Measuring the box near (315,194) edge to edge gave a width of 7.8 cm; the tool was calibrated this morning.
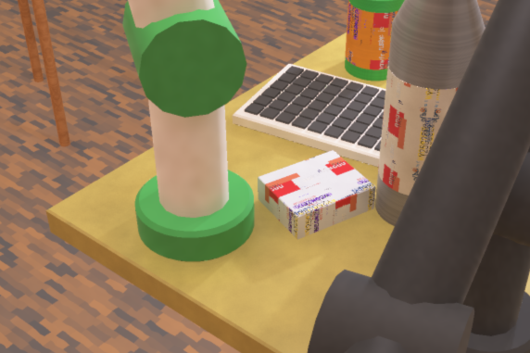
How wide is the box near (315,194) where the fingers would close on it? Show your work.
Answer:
Actual span = 7.8 cm (as stated)
So the width is 7.8 cm.
